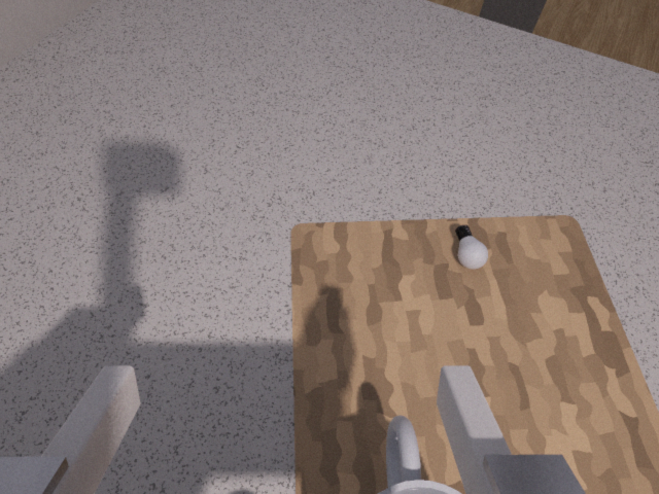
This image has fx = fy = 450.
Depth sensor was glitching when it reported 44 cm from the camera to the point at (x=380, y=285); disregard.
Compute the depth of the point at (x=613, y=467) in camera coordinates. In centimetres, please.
Roughly 30.2 cm from the viewpoint.
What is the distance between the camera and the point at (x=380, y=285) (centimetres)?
It's 36.8 cm away.
